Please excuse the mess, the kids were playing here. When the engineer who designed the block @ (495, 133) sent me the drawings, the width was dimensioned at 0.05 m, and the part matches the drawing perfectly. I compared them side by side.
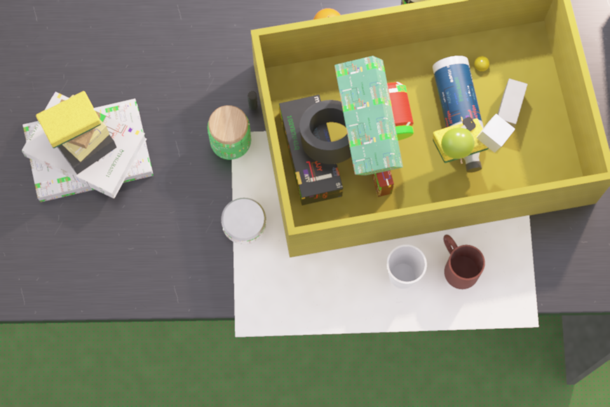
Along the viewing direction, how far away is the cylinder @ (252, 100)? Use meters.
roughly 2.87 m
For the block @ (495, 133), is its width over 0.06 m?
no
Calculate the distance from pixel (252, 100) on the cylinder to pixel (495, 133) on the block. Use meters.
roughly 0.53 m
